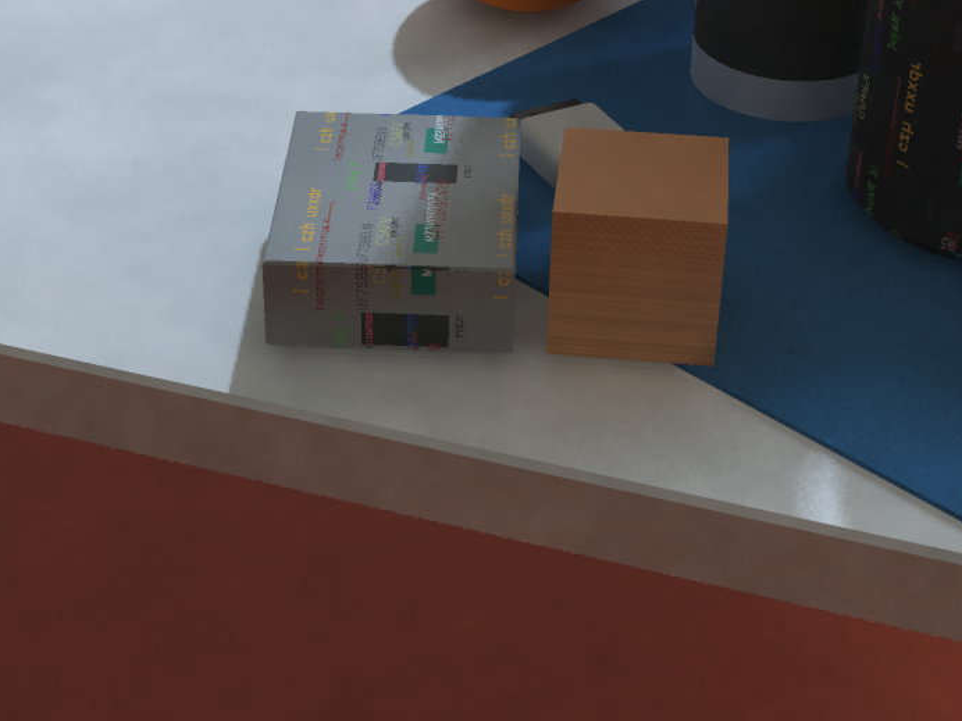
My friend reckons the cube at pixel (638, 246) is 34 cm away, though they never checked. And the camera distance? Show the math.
Real size ≈ 4.5 cm
Edges: (553, 239), (725, 252)
Size in the image = sqrt((725 - 553)^2 + (252 - 239)^2) = 172 px
Focal length ≈ 2060 px
Depth = focal length * real size / size in the image = 2060 * 4.5 / 172 = 53.9 cm
